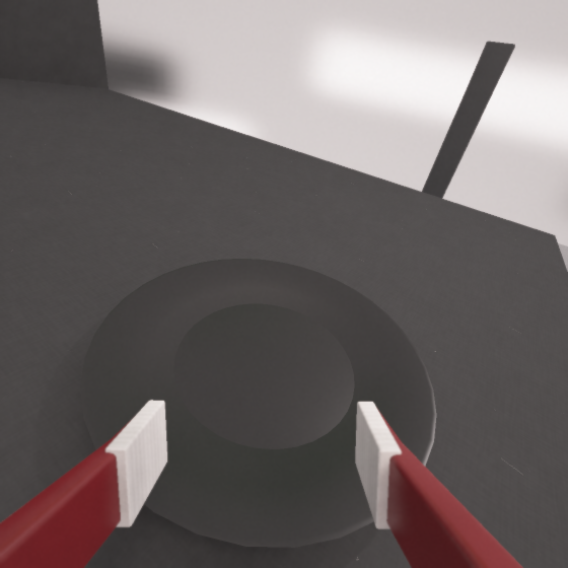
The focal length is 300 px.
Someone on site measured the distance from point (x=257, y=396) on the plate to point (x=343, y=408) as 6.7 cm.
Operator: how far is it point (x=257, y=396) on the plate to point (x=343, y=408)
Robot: 6.7 cm
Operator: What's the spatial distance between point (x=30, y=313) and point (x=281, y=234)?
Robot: 32.5 cm
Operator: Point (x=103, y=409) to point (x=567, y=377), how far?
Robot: 42.7 cm
